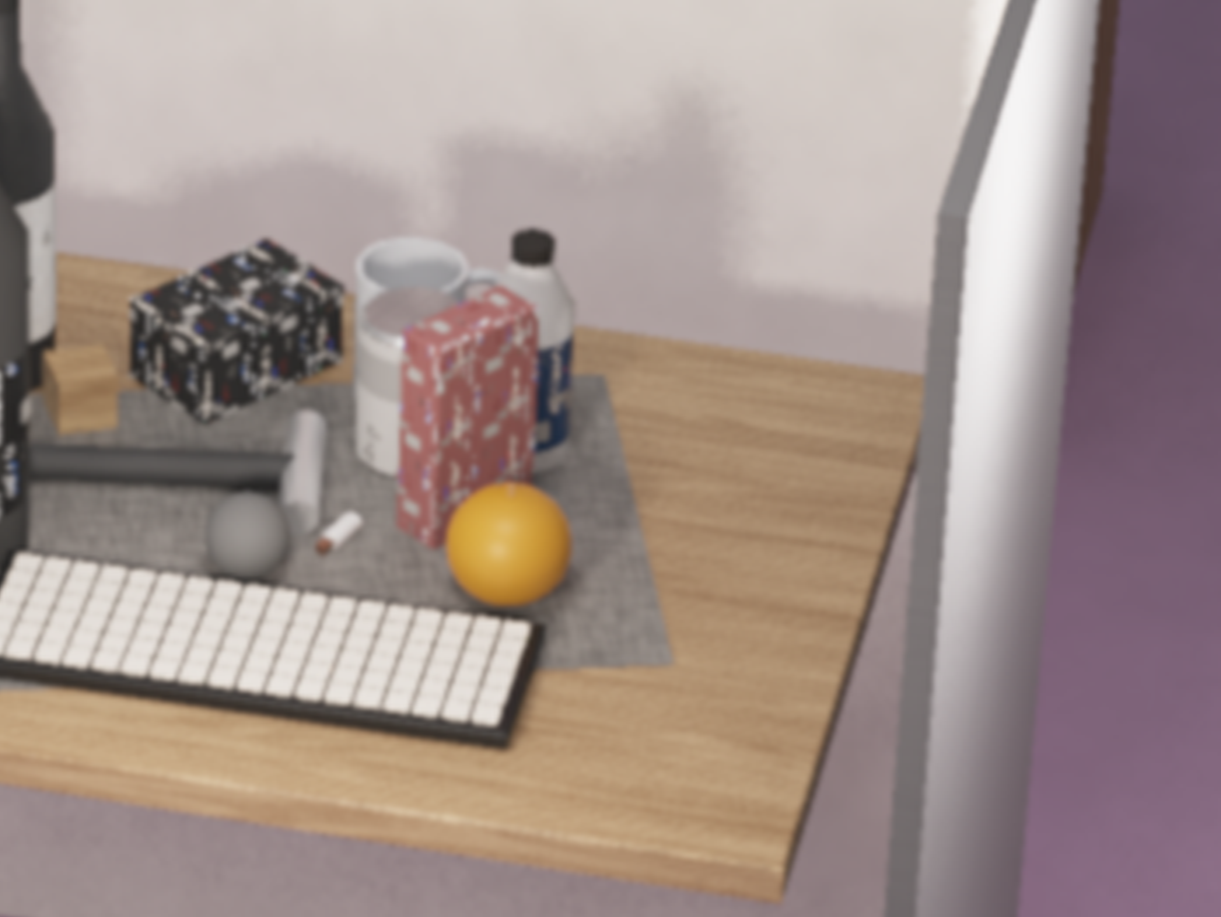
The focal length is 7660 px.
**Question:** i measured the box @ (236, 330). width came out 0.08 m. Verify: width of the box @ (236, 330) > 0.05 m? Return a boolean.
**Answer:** true

